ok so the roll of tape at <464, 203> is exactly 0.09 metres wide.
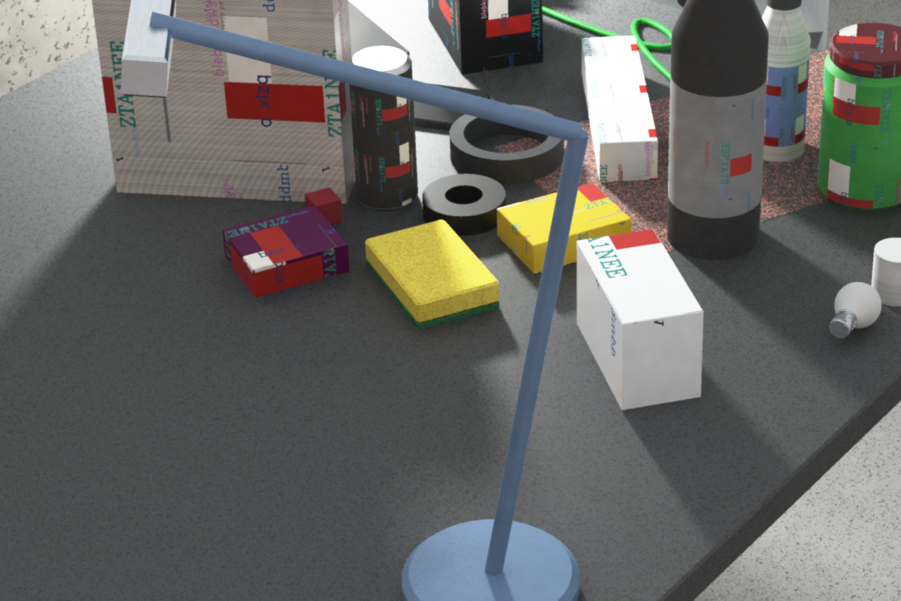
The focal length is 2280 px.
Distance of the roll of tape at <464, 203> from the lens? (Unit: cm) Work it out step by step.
Actual size ≈ 9.0 cm (given)
Opposite edges: (422, 204), (505, 204)
Size in pixels = 505 - 422 = 83 px
Distance = focal length · actual size / size in pixels = 2280 · 9.0 / 83 = 247.2 cm
